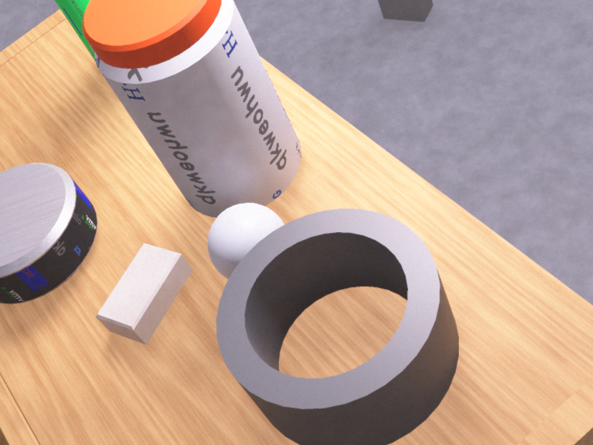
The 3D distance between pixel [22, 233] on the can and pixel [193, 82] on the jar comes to 6 in.
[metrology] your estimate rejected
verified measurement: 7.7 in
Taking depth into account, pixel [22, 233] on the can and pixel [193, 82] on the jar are 7.7 in apart.
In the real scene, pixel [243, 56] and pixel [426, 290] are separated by 7.6 in, point to point.
